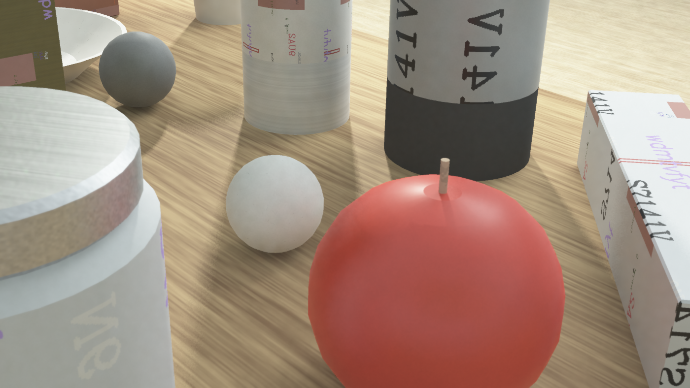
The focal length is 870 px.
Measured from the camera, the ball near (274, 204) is 34 cm away.
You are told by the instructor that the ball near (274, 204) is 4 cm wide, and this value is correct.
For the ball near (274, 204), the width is 4 cm.
